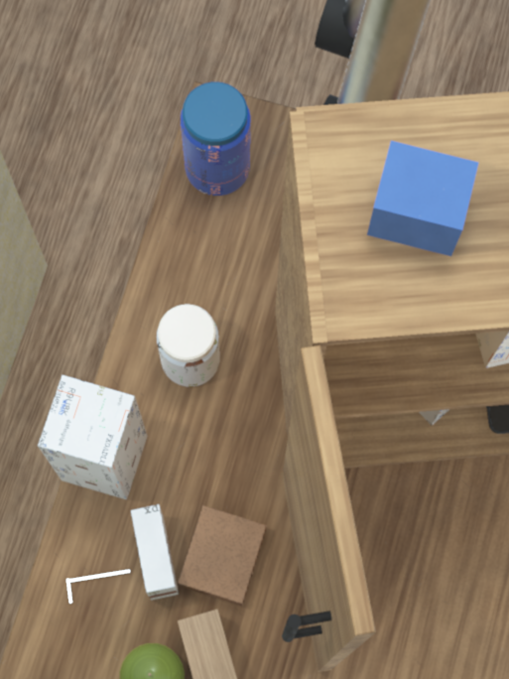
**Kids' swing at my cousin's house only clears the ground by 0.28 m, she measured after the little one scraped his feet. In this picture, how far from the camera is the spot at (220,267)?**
1.542 m

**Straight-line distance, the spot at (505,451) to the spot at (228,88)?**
0.471 m

